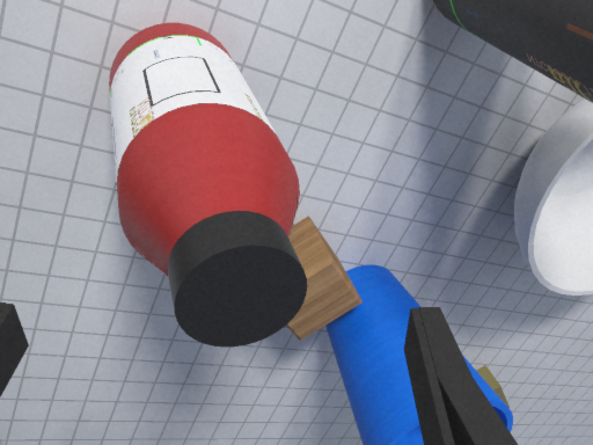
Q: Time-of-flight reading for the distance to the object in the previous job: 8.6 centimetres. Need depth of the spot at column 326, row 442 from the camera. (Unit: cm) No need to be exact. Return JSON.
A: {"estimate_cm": 40}
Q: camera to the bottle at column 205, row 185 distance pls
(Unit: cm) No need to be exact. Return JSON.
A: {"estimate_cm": 13}
